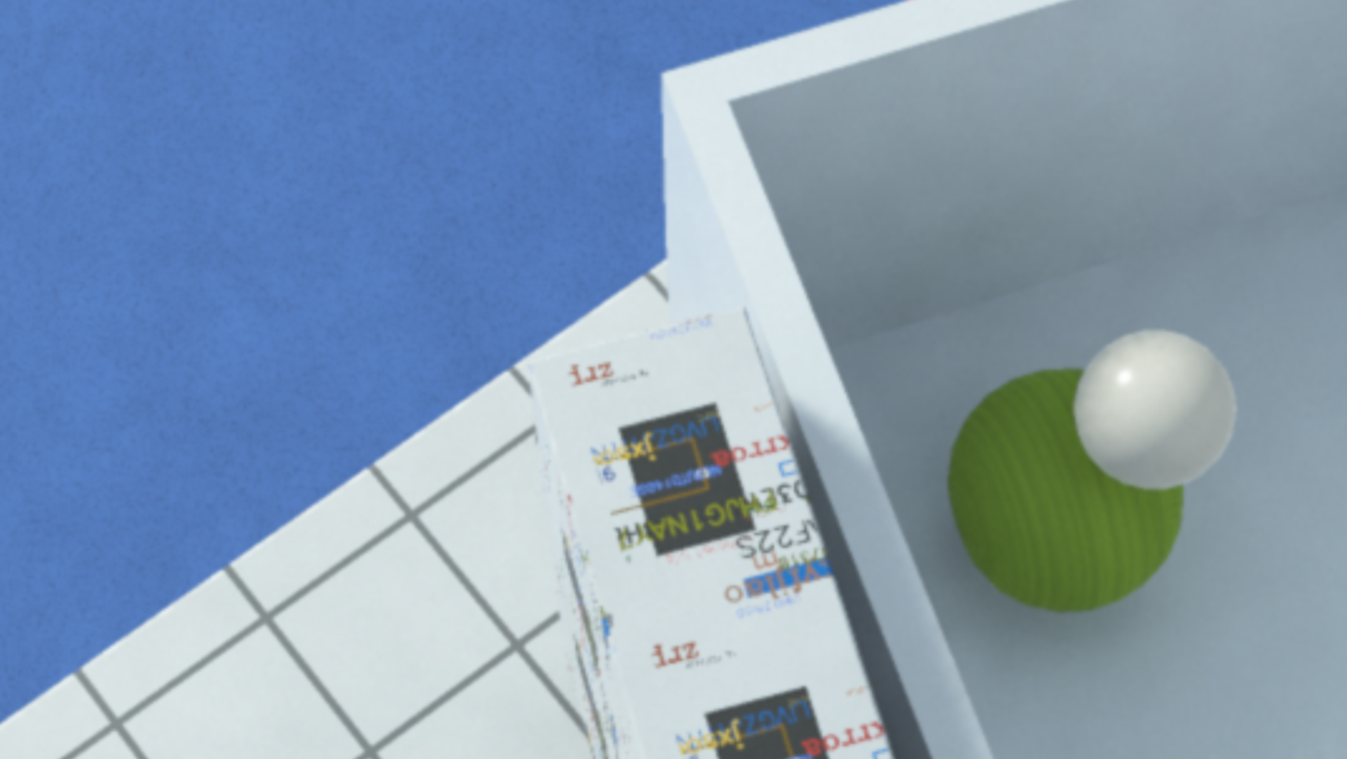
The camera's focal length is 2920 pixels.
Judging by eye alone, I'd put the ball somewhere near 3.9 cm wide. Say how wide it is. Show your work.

Distance from the camera ~ 78.8 cm
Edge pixels: (1098, 465), (1210, 353)
Apparent size = sqrt((1210 - 1098)**2 + (465 - 353)**2) = 158 px
Real size = distance from the camera * apparent size / focal length = 78.8 * 158 / 2920 = 4.3 cm
